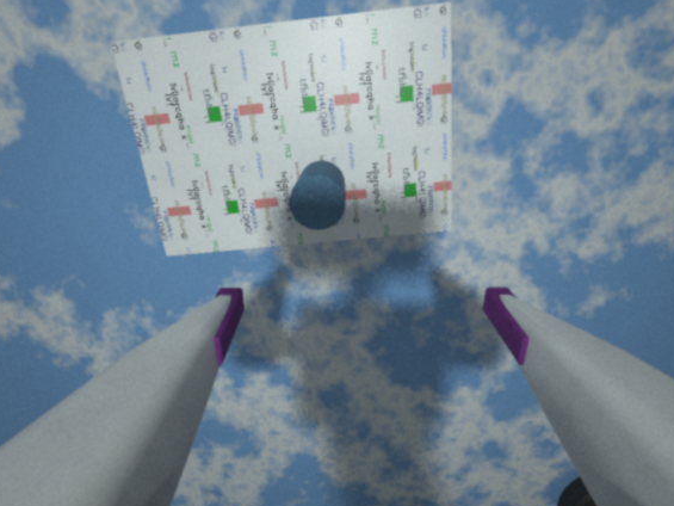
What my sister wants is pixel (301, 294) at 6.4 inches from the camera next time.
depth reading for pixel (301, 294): 12.5 inches.
